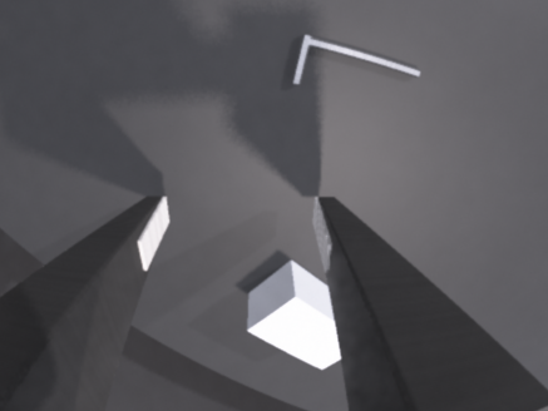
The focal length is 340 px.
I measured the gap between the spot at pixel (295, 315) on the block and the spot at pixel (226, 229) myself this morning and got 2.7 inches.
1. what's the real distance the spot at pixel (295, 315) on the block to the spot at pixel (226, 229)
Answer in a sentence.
The spot at pixel (295, 315) on the block and the spot at pixel (226, 229) are 2.7 inches apart.
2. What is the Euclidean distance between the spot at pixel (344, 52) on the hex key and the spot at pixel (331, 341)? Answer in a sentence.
Taking depth into account, the spot at pixel (344, 52) on the hex key and the spot at pixel (331, 341) are 7.1 inches apart.
